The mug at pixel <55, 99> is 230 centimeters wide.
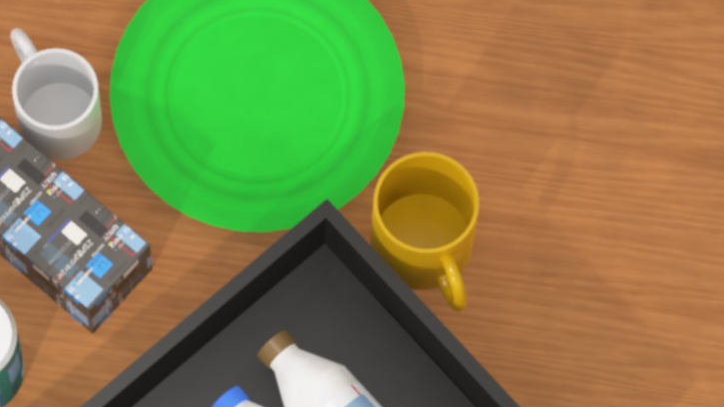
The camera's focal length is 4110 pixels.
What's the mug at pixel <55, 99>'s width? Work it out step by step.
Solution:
230 centimeters can't be right, so I'll go by the picture.
Distance ≈ 328.0 cm
Endpoints: (13, 97), (97, 87)
Size in the image = sqrt((97 - 13)^2 + (97 - 87)^2) = 85 px
True size = distance * size in the image / focal length = 328.0 * 85 / 4110 = 6.8 cm
